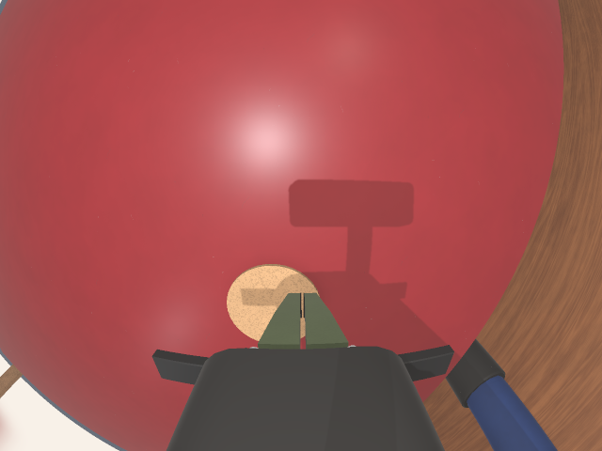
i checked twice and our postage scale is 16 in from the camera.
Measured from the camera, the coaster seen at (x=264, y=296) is 9 in away.
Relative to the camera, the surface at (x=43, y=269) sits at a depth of 8 in.
